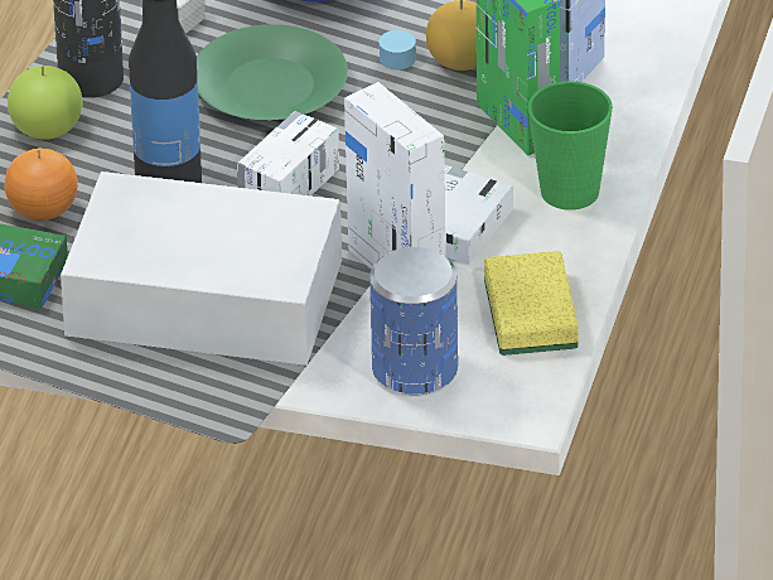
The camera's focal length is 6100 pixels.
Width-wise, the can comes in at 0.07 m.
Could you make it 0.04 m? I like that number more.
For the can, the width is 0.07 m.
